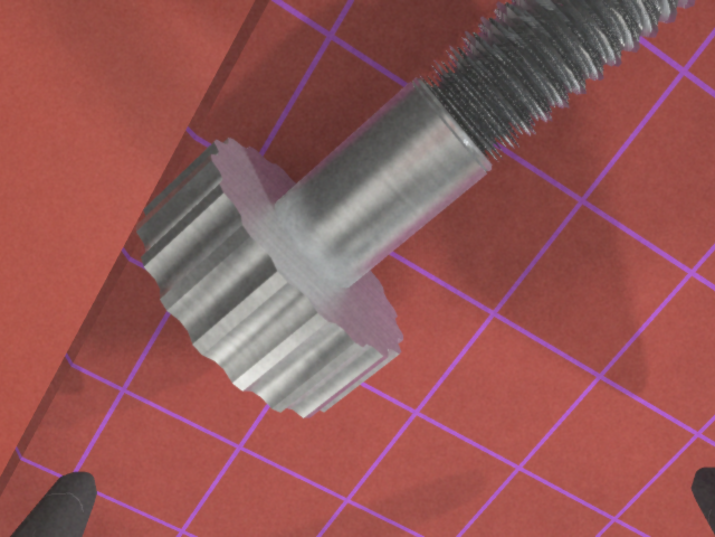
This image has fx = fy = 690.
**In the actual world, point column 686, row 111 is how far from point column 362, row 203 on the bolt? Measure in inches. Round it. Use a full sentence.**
The Euclidean distance from point column 362, row 203 on the bolt to point column 686, row 111 measures 2 in.

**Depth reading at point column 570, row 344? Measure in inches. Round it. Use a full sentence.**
Point column 570, row 344 sits 5 in from the camera.

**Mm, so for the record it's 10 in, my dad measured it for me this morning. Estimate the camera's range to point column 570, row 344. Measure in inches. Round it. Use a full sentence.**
The z-distance from the camera to point column 570, row 344 is 10 in.

